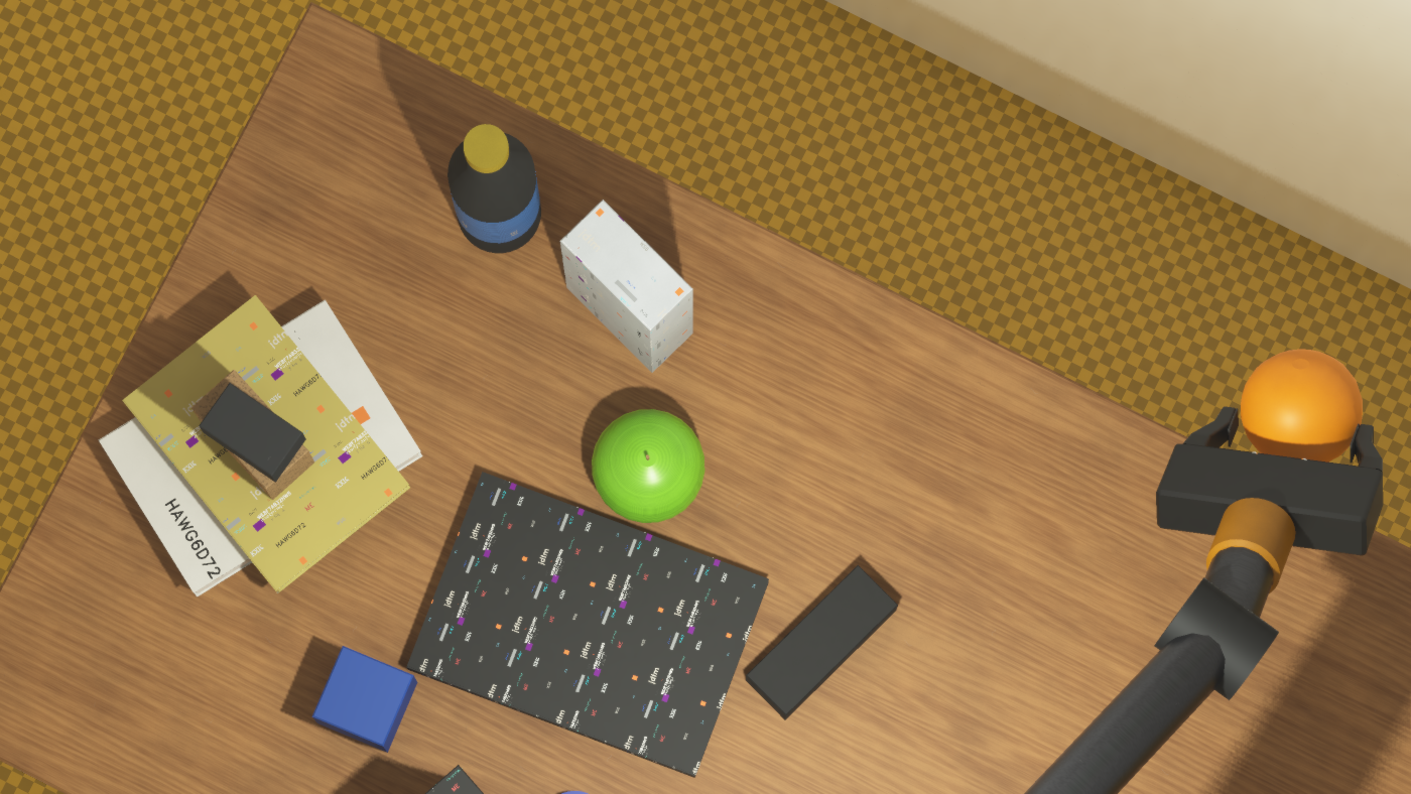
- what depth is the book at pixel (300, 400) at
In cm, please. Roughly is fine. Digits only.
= 354
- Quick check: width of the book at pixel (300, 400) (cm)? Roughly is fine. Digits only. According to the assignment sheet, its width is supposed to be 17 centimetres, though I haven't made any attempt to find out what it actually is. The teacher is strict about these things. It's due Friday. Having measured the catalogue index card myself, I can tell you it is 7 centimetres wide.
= 12
